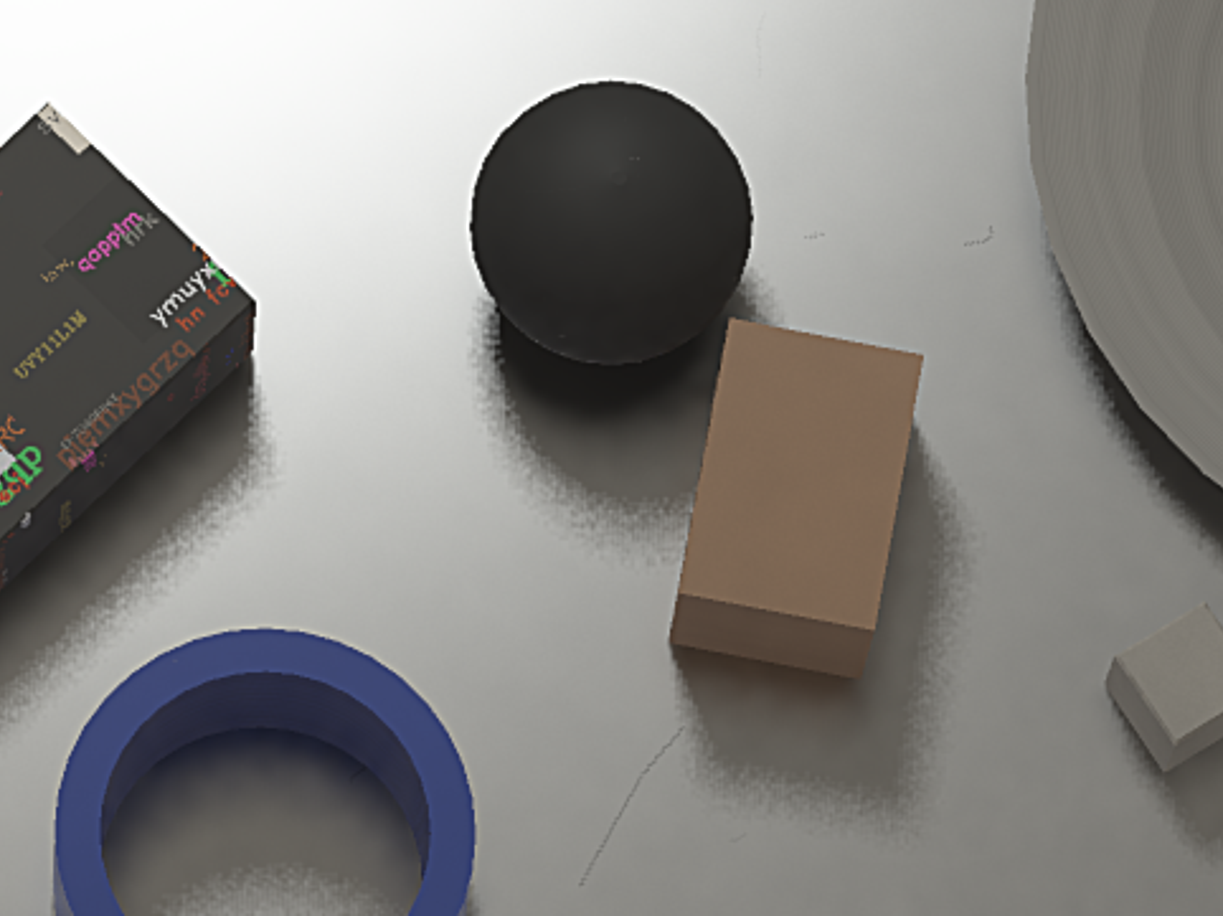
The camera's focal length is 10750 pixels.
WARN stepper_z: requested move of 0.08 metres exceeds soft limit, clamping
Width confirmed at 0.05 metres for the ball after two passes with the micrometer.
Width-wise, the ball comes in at 0.05 metres.
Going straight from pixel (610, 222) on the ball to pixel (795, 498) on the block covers 0.06 metres.
